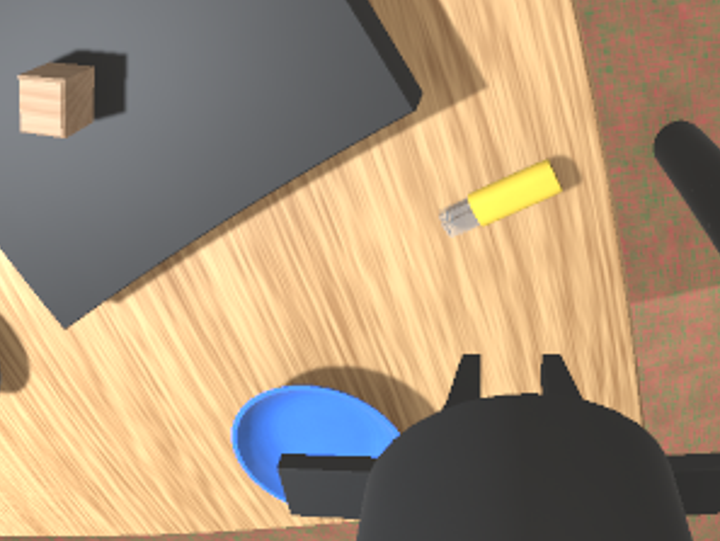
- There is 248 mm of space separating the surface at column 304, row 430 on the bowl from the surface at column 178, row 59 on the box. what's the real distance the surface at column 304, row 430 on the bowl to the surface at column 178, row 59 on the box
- 248 mm
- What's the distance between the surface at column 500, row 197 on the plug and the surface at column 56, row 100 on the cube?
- approx. 212 mm
